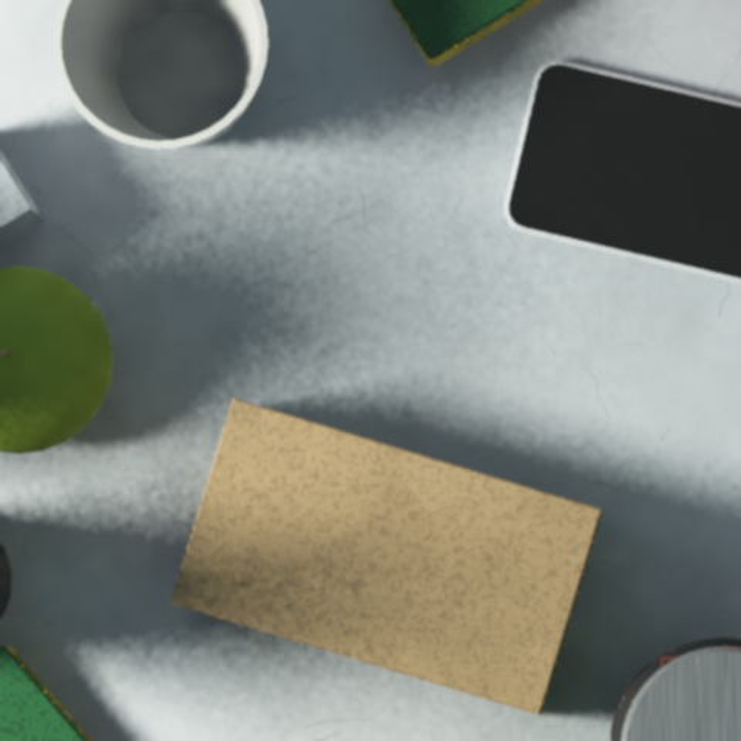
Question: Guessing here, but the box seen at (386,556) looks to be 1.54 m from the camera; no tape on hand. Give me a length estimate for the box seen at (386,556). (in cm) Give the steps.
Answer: Distance: about 186.4 cm
Edge pixels: (200, 500), (571, 612)
Size in pixels = sqrt((571 - 200)^2 + (612 - 500)^2) = 388 px
Focal length: about 4670 px
Real size = distance * size in pixels / focal length = 186.4 * 388 / 4670 = 15.5 cm
